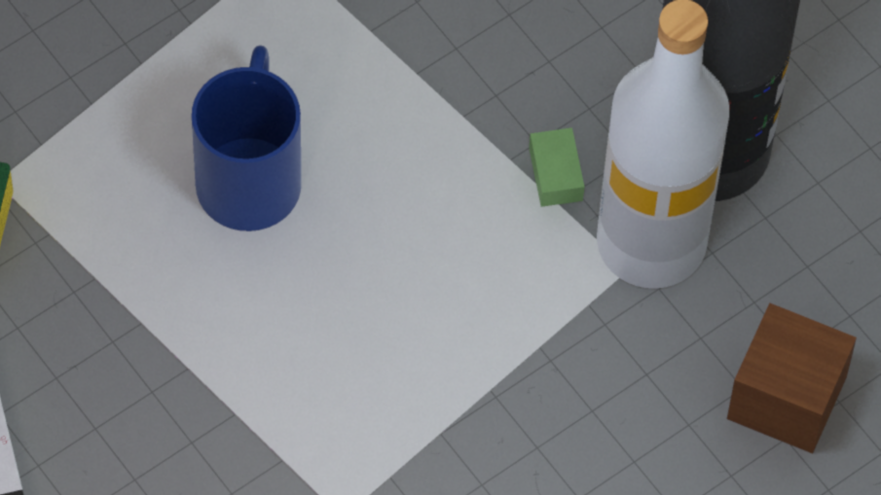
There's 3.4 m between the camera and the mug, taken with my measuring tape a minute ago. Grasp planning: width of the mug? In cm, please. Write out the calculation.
Distance ≈ 340.0 cm (your figure)
Opposite edges: (193, 139), (300, 137)
Apparent size = √((300 - 193)² + (139 - 137)²) = 107 px
Focal length ≈ 4460 px
Real size = distance · apparent size / focal length = 340.0 · 107 / 4460 = 8.2 cm
